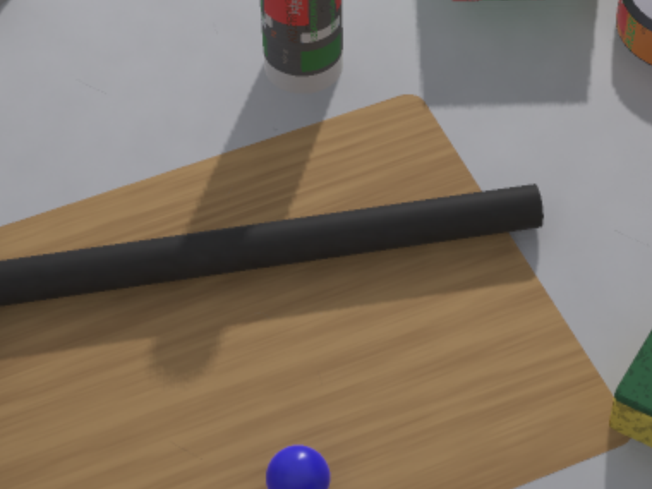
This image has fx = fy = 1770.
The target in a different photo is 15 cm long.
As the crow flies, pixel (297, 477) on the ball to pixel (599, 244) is 23.6 cm.
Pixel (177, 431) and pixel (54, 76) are 26.9 cm apart.
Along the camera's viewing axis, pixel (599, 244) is 98 cm out.
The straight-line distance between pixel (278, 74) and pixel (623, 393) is 30.2 cm.
